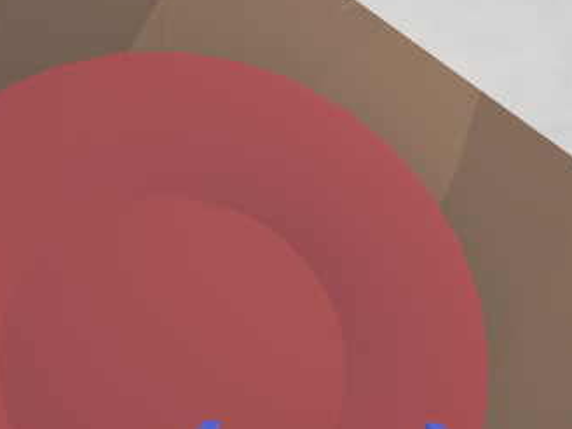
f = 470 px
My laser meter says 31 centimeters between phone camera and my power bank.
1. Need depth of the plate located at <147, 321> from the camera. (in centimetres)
I'd say 18.8 centimeters.
